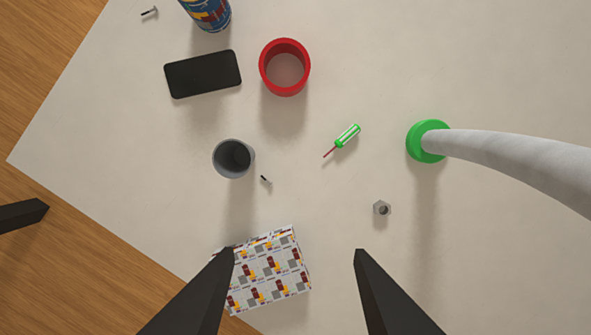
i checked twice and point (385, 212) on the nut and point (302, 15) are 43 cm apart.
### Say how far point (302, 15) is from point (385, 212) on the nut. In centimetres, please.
43 cm.

